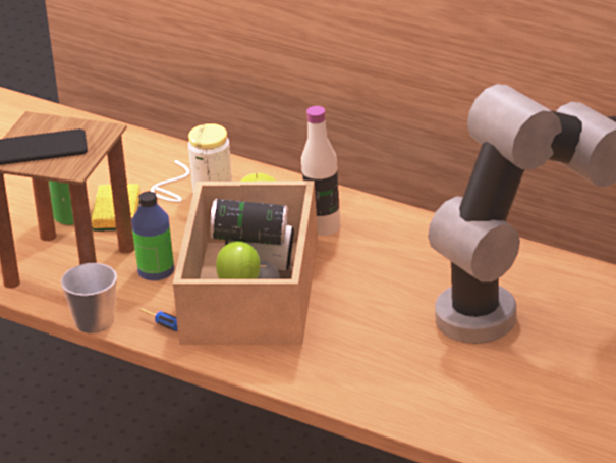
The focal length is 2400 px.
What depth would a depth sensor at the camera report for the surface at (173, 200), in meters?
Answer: 4.22 metres.
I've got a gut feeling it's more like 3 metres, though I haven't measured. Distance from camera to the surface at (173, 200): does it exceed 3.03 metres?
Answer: Yes.
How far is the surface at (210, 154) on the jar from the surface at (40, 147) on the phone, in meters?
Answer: 0.36 metres.
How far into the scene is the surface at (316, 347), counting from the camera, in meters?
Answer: 3.83 metres.
